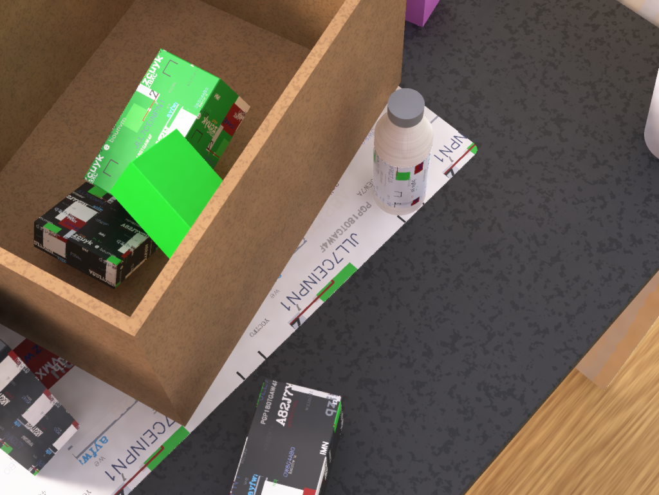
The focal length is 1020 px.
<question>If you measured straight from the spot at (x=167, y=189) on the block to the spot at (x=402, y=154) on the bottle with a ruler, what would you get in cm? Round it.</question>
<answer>20cm</answer>
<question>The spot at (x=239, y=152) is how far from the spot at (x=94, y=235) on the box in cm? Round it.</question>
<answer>17cm</answer>
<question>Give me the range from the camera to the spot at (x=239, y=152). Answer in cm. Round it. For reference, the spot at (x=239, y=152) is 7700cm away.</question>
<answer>I think there's been a mix-up: it looks like 98cm, not 7700cm.</answer>
